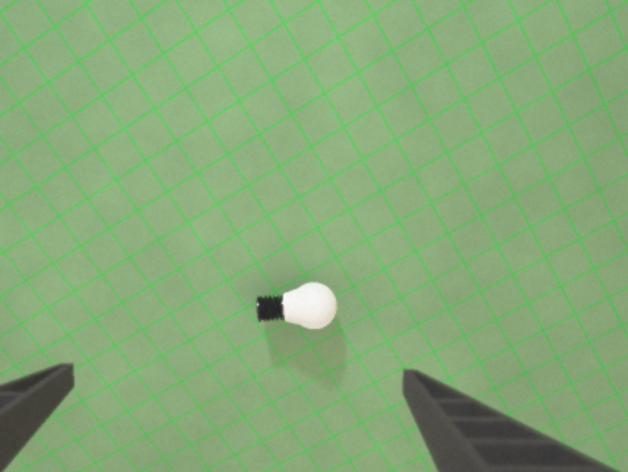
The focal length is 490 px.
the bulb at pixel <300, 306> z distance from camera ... 24.7cm
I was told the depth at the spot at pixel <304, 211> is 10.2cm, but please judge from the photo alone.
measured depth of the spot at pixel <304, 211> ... 25.5cm
